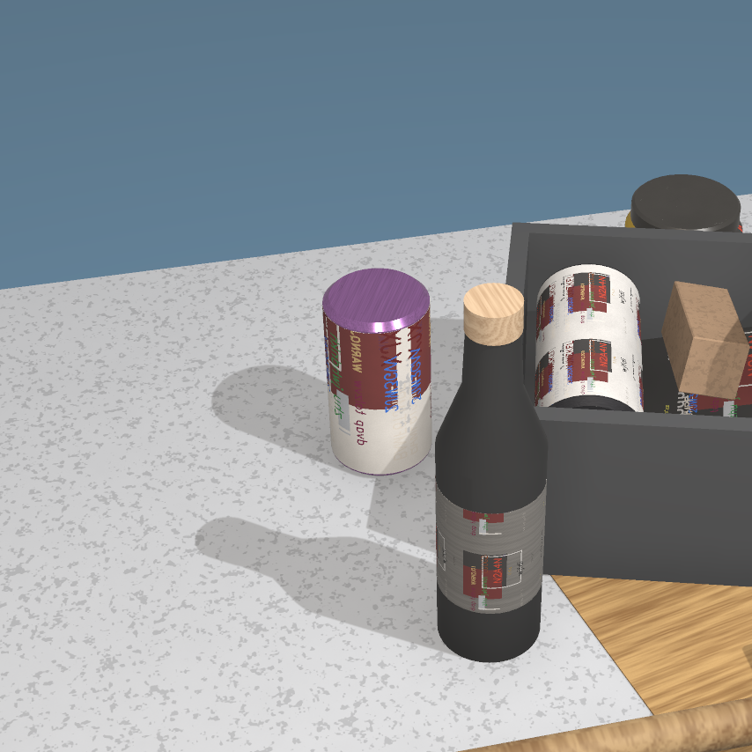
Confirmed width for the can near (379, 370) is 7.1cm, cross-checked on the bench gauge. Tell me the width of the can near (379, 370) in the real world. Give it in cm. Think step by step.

Physical span = 7.1 cm (as stated)
There's nothing to calculate: the width is 7.1 cm.
